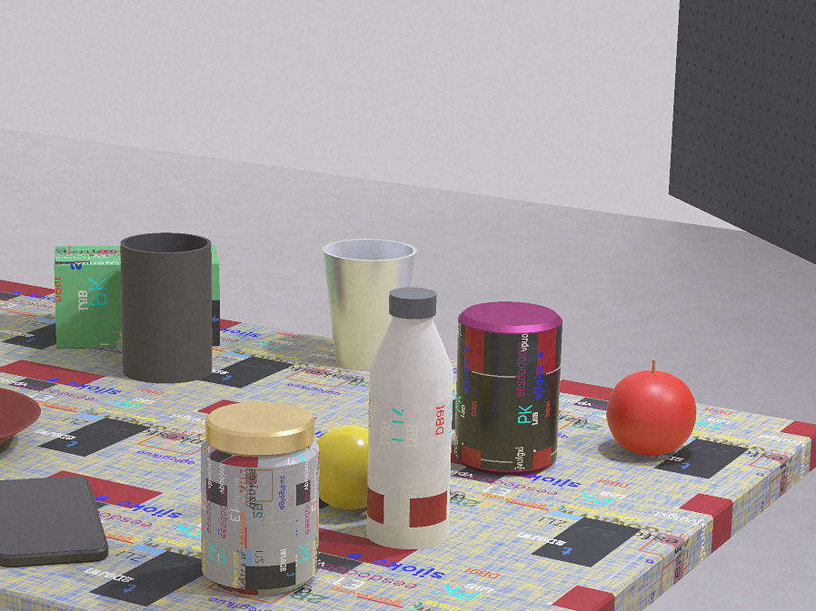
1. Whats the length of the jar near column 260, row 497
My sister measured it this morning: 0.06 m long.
0.06 m end to end.
